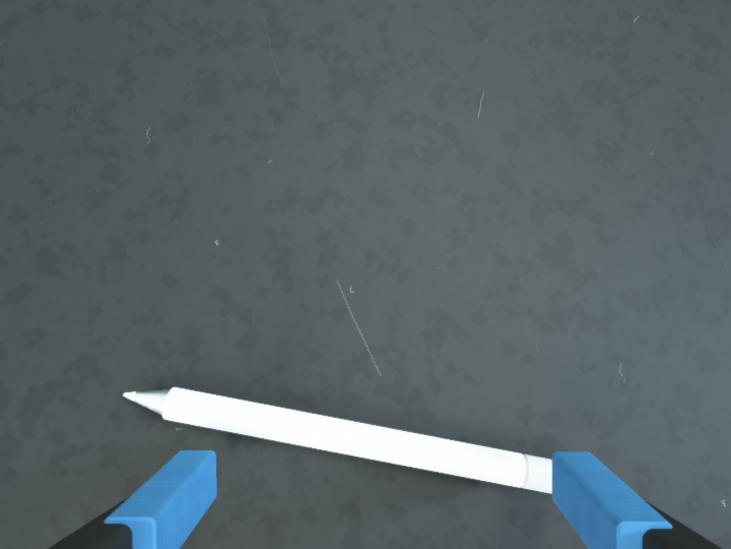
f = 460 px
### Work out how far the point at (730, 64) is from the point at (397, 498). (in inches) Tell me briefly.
Roughly 8.5 in in a straight line.

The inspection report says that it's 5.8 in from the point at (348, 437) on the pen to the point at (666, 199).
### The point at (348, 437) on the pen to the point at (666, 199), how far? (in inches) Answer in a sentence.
I get 5.8 in.

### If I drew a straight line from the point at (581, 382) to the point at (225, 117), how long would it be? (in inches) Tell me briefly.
Straight line: 6.4 in.

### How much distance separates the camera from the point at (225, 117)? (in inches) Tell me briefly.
7 in from the camera.

